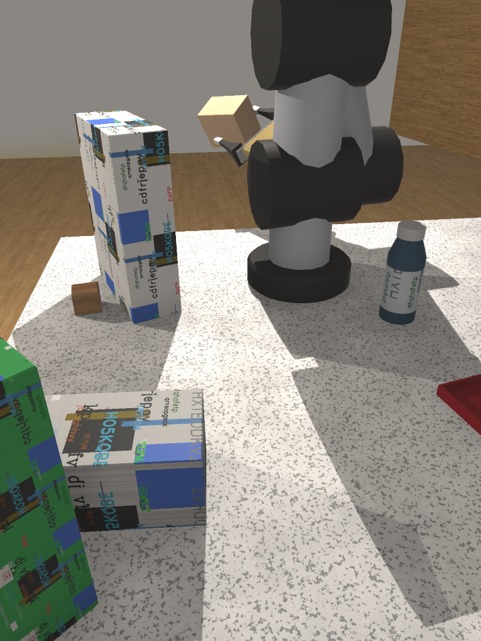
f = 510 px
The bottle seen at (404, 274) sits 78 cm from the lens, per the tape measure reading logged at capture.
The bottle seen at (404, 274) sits 78 cm from the camera.
